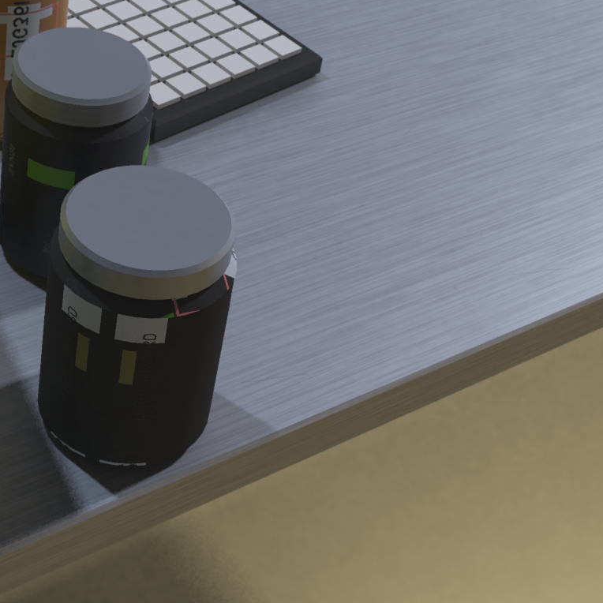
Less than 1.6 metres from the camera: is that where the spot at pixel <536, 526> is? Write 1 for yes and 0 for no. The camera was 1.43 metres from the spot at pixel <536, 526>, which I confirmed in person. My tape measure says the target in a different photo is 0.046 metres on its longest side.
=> 1
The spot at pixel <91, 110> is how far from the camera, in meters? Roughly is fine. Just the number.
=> 0.54
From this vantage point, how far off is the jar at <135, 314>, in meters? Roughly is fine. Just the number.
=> 0.48
